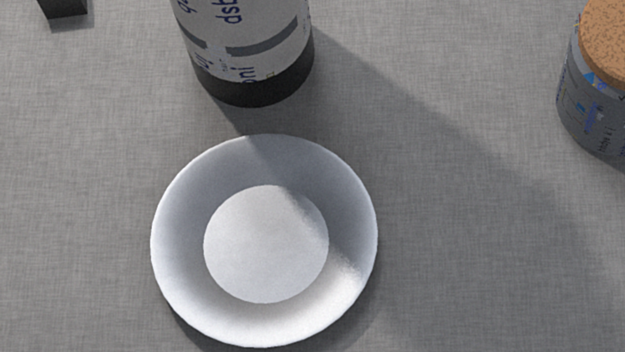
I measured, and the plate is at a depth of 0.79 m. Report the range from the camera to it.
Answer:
0.79 m
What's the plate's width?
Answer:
~0.15 m
